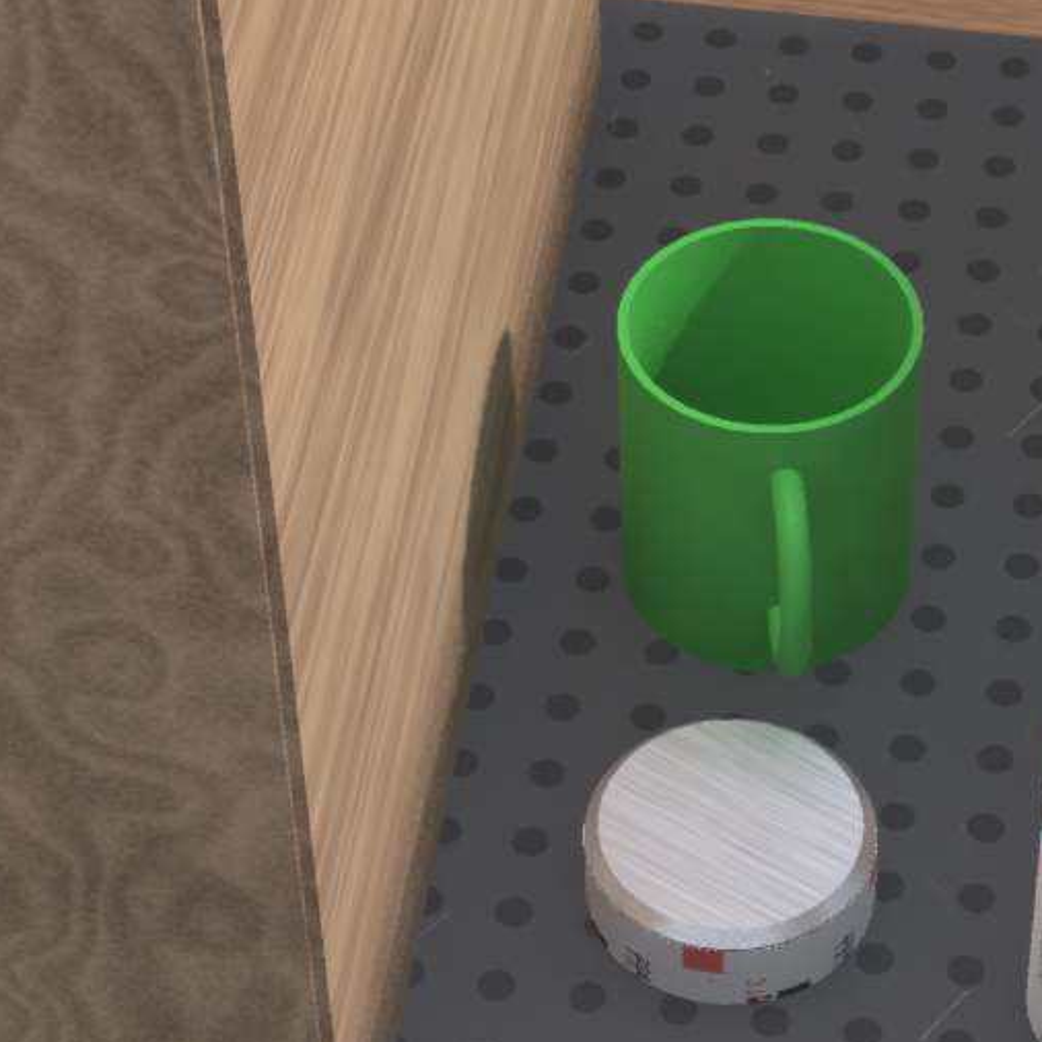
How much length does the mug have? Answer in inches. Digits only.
5.5
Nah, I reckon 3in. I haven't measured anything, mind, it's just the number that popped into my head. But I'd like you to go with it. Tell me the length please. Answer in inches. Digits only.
5.5
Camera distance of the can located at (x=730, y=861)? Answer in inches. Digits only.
45.8
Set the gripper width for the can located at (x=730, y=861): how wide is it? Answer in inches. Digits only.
3.3
